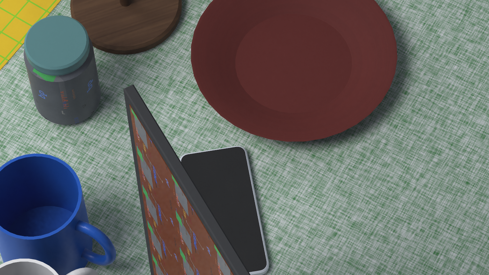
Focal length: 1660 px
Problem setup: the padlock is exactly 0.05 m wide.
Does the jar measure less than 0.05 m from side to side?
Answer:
no
